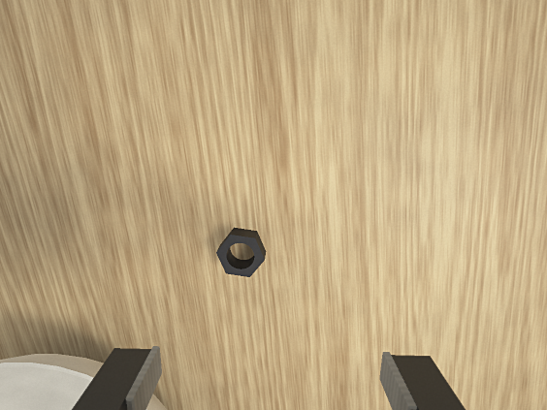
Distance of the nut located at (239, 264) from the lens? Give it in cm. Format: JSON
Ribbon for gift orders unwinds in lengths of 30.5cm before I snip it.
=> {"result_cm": 20}
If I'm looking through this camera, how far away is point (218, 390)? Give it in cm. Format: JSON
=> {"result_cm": 23.3}
